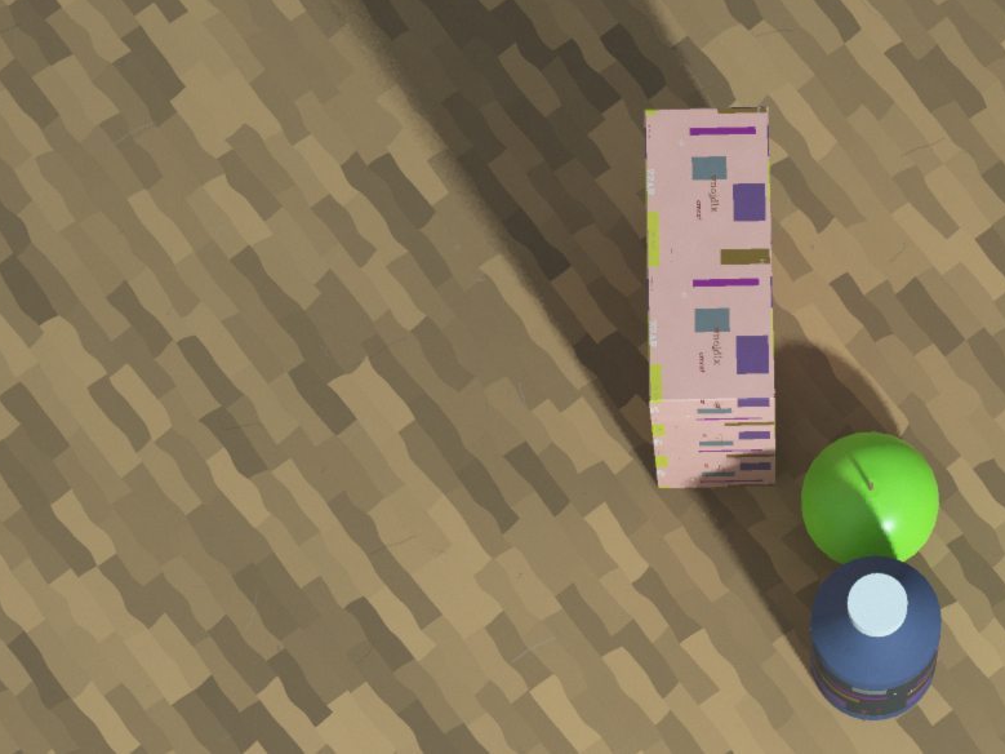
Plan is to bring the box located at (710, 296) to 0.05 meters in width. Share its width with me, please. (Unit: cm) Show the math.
Distance from the camera: about 294.7 cm
Edge pixels: (648, 298), (772, 296)
Apparent span = sqrt((772 - 648)^2 + (298 - 296)^2) = 124 px
Focal length: about 5900 px
True span = distance from the camera * apparent span / focal length = 294.7 * 124 / 5900 = 6.2 cm
